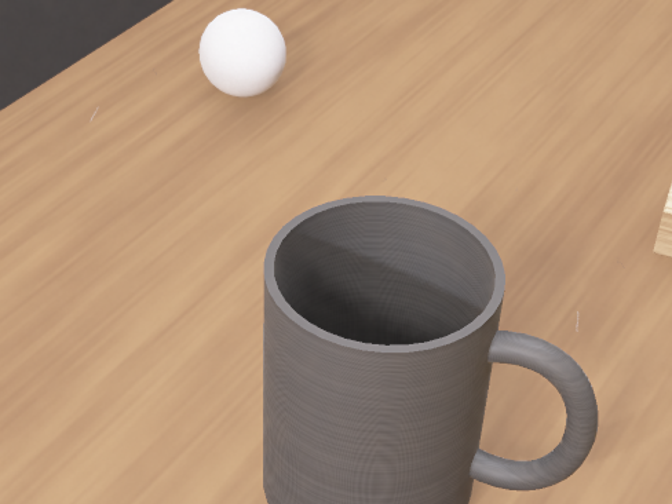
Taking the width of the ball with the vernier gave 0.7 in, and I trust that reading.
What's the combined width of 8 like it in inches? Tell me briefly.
That comes to 5.6 in.
